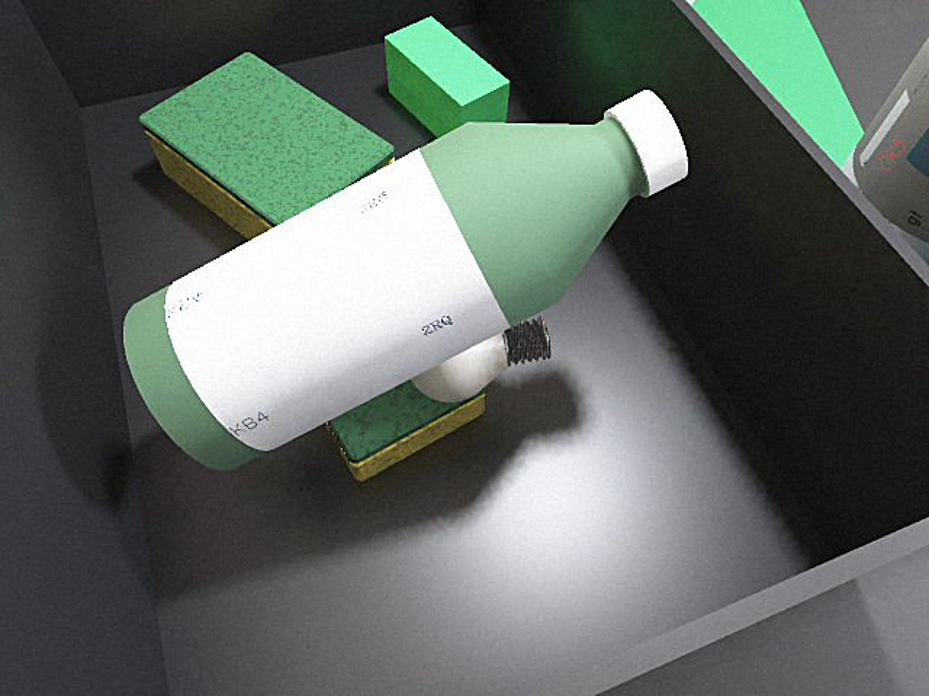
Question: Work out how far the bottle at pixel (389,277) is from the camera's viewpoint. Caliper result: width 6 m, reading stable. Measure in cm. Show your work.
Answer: 6 m can't be right, so I'll go by the picture.
Physical size ≈ 6.0 cm
Endpoints: (365, 178), (458, 352)
Apparent size = √((458 − 365)² + (352 − 178)²) = 197 px
Focal length ≈ 680 px
Depth = focal length × physical size ÷ apparent size = 680 × 6.0 ÷ 197 = 20.7 cm
